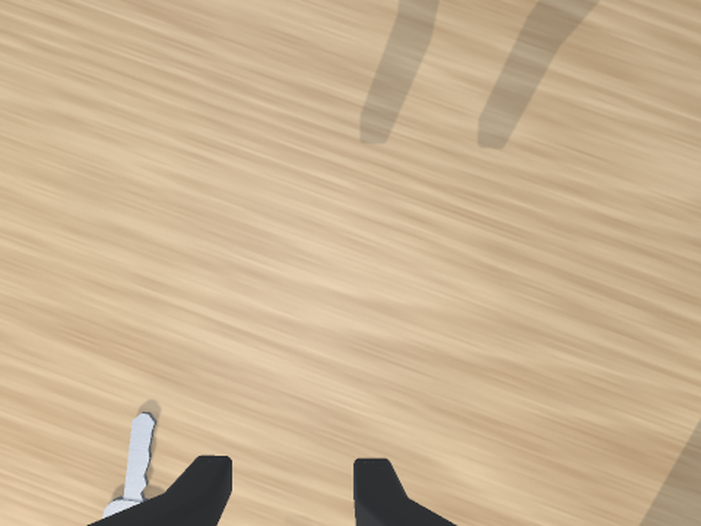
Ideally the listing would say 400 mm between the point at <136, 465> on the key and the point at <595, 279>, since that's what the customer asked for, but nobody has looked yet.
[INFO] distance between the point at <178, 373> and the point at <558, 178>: 164 mm
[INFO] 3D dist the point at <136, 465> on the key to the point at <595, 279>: 188 mm
